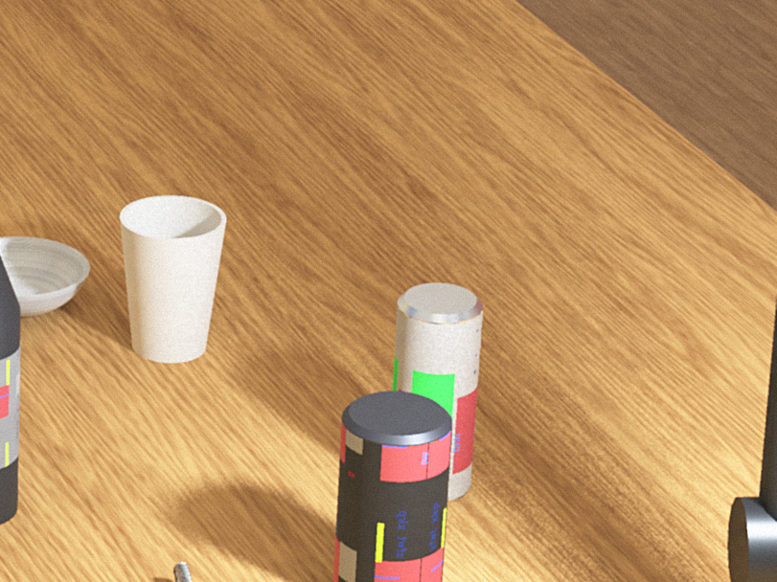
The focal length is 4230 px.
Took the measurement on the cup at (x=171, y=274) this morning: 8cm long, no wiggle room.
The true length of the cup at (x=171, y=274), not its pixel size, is 8cm.
